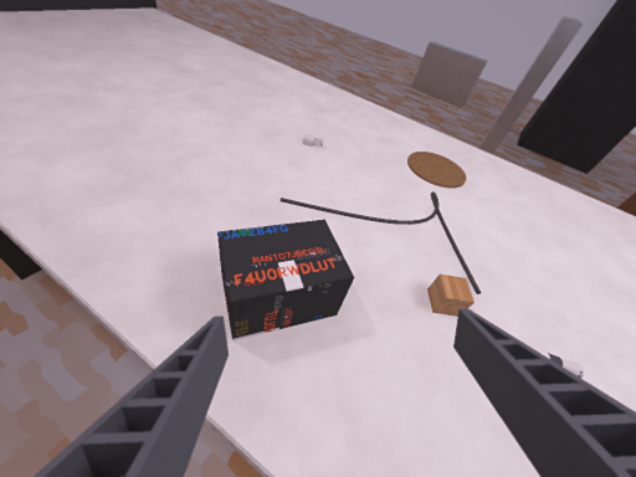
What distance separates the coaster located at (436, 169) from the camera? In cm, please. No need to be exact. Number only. 48
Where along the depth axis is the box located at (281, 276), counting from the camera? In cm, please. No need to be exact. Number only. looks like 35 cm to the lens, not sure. 21
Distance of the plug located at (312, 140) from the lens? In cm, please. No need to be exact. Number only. 45
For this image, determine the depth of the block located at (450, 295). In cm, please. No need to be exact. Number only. 27
